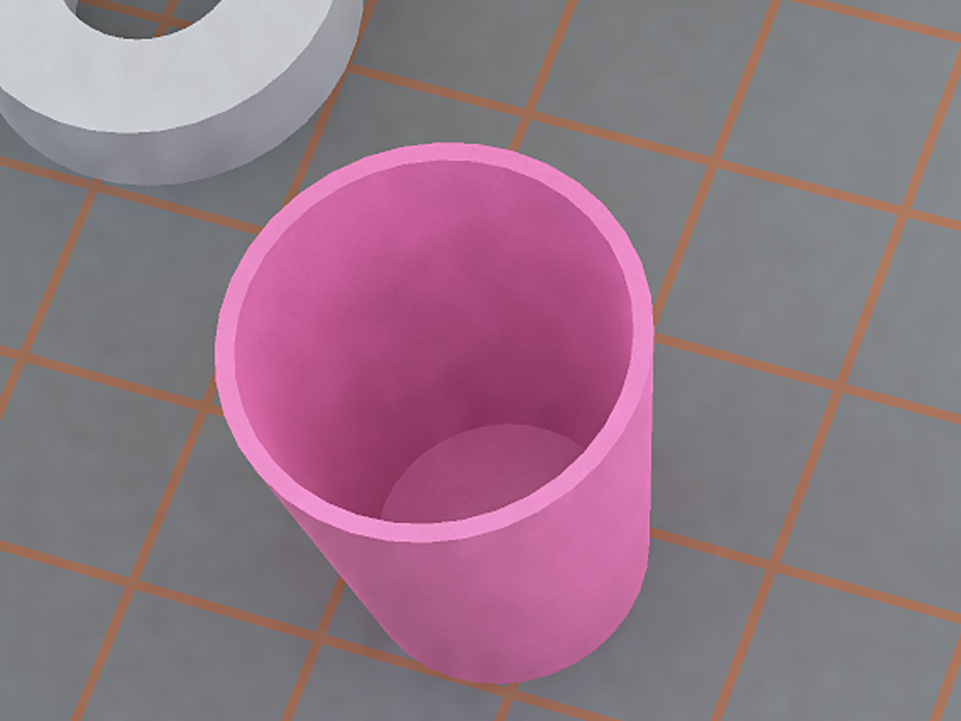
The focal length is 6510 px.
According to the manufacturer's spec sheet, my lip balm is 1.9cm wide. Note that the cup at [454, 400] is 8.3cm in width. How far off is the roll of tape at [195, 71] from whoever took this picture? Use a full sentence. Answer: The range from the camera to the roll of tape at [195, 71] is 138.9cm.
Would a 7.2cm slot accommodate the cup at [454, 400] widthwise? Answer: Nope
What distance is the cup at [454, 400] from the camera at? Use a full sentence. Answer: The camera depth at the cup at [454, 400] is 135cm.
